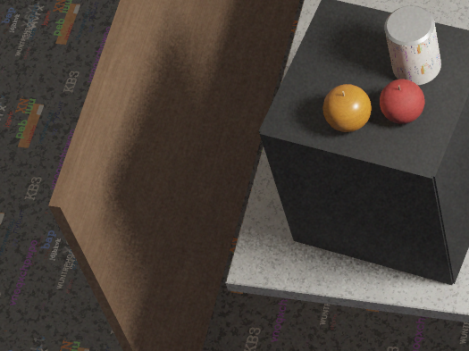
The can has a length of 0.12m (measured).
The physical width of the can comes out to 0.07m.
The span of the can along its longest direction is 0.12m.
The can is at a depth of 2.58m.
